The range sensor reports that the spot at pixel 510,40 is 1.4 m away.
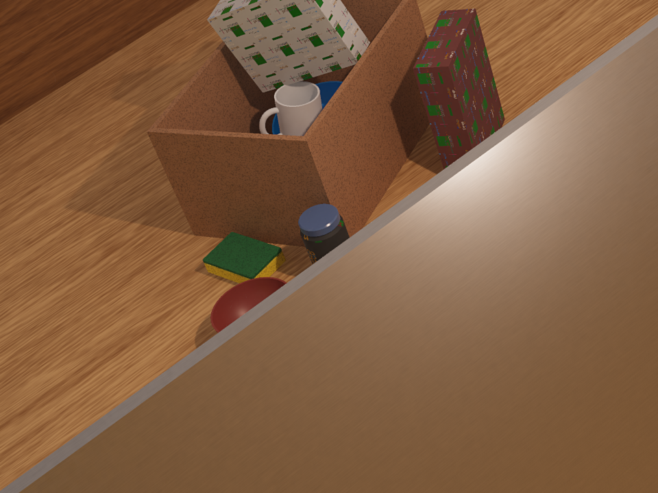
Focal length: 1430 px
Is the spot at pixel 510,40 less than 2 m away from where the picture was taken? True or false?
True
